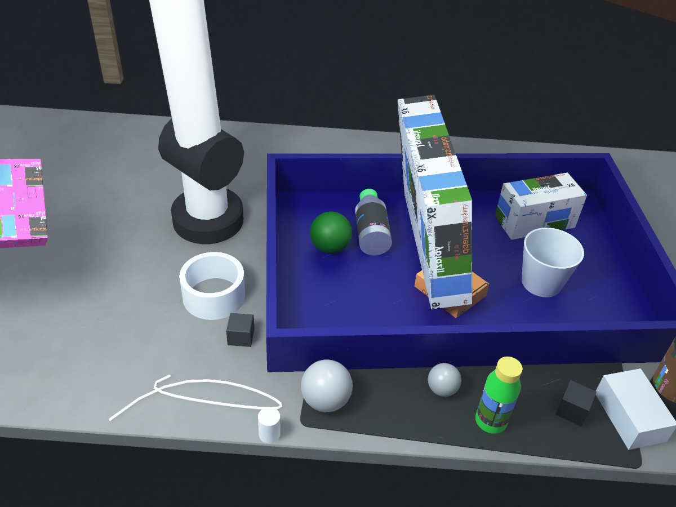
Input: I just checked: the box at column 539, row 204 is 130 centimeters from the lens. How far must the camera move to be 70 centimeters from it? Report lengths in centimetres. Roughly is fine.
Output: It works out to 60 centimeters.
